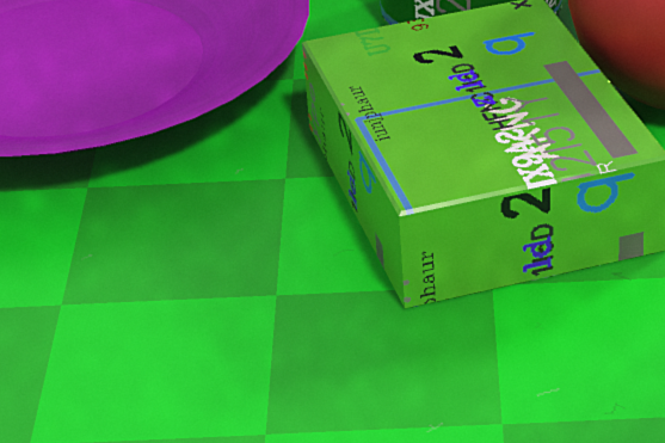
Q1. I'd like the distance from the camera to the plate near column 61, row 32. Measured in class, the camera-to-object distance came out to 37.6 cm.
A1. It's 37.6 cm, as stated.

